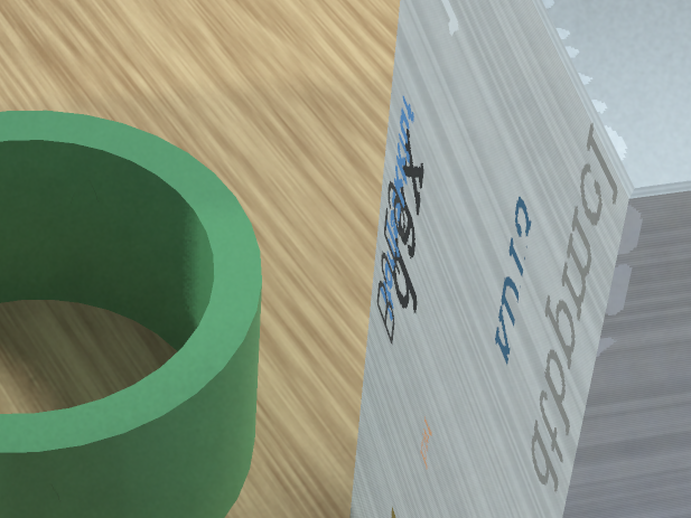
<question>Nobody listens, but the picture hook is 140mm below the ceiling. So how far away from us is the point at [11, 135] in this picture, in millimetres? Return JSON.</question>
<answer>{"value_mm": 456}</answer>
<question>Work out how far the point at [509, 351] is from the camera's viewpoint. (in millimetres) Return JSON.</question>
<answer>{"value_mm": 301}</answer>
